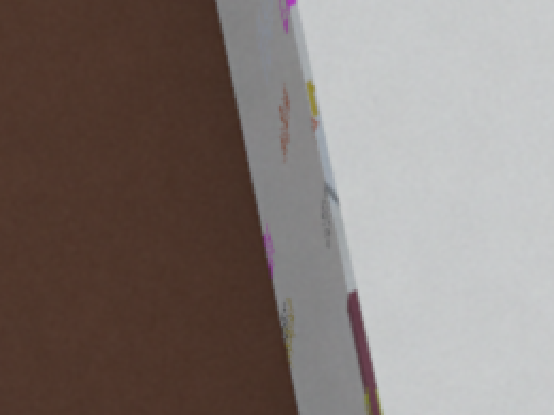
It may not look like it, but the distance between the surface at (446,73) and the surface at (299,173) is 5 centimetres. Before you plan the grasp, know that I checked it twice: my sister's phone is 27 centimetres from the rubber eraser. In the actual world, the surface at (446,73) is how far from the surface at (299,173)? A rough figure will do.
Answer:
5 centimetres
